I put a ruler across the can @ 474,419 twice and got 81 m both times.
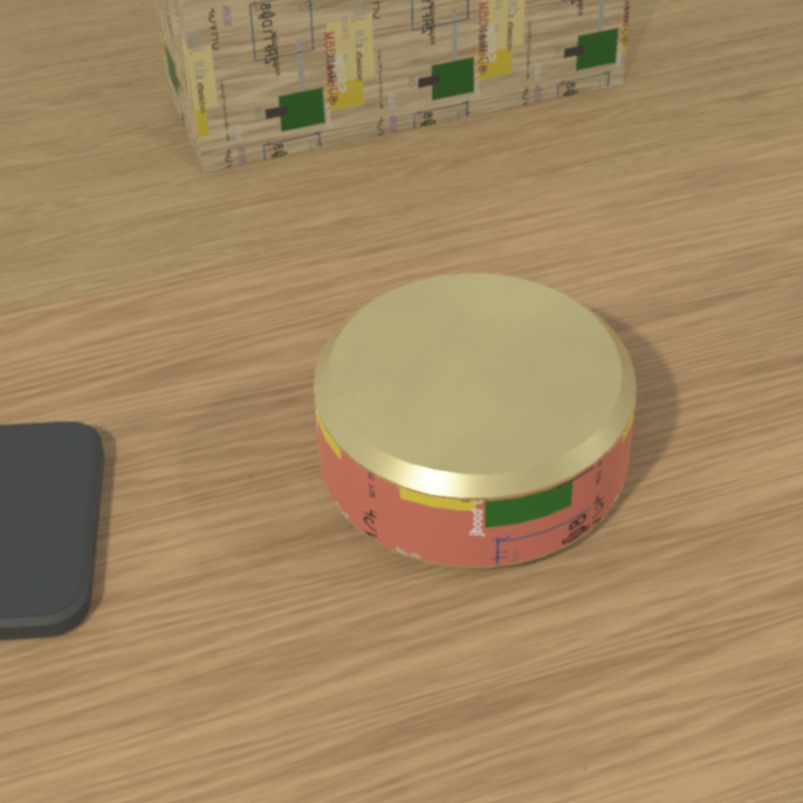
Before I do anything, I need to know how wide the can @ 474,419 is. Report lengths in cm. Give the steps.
81 m can't be right, so I'll go by the picture.
Distance: about 44.0 cm
Endpoints: (316, 420), (632, 420)
Apparent span = 632 - 316 = 316 px
Focal length: about 1710 px
True span = distance * apparent span / focal length = 44.0 * 316 / 1710 = 8.1 cm
